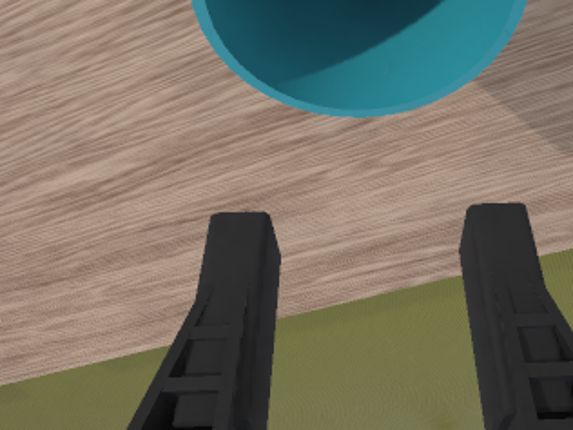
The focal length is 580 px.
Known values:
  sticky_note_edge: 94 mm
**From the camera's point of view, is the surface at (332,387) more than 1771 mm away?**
Yes

